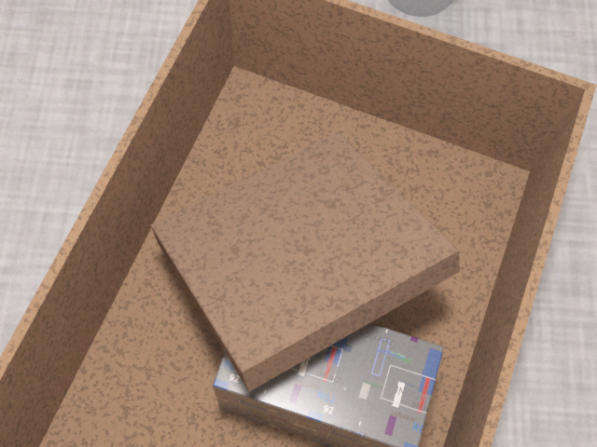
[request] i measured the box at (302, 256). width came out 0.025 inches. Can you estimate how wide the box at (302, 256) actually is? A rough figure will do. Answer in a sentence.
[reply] About 6 inches, going by the photo. Is 0.025 inches a typo?
